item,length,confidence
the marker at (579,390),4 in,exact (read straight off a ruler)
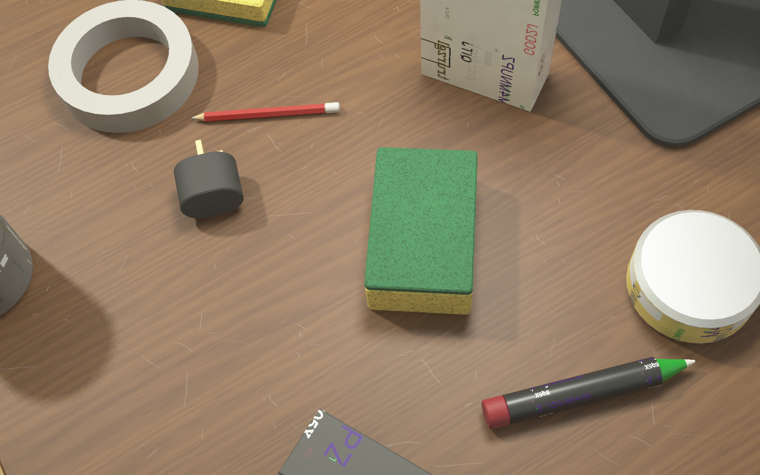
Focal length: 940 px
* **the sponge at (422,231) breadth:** 2 in
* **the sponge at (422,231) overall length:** 3 in
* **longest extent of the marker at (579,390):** 4 in
